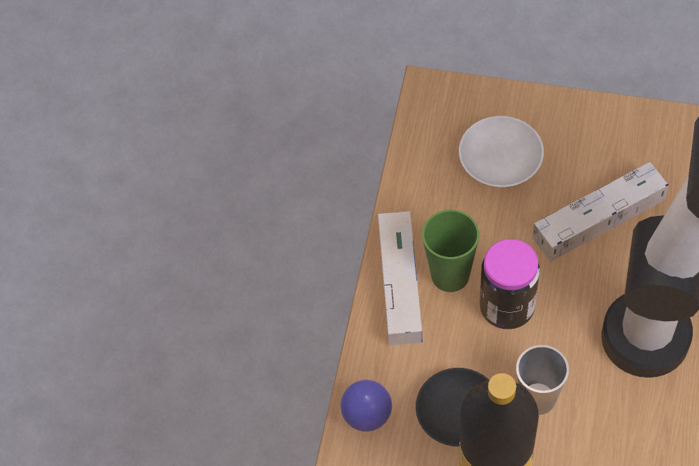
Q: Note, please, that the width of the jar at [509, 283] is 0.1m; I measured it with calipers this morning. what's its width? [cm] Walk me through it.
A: Physical span ~ 10.0 cm (from the question)
There's nothing to calculate: the width is 10.0 cm.
